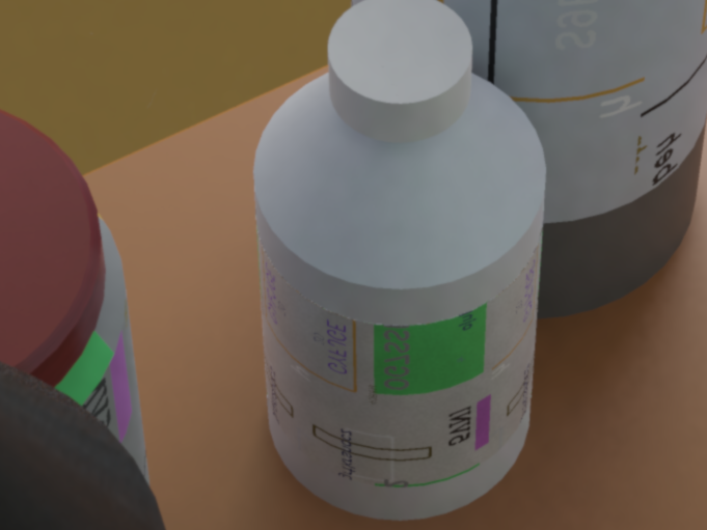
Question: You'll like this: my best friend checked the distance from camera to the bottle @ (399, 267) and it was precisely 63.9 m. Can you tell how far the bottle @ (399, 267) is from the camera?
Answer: Roughly 63.9 centimetres. The 63.9 m figure must have the wrong number or unit.

